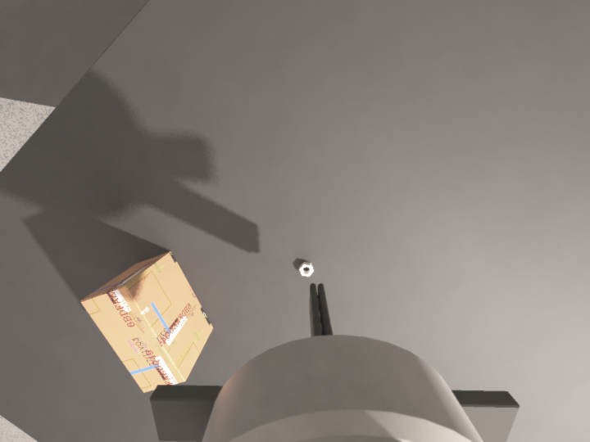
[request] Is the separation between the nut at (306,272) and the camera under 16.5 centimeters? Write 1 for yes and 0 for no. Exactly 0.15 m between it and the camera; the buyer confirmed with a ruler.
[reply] 1
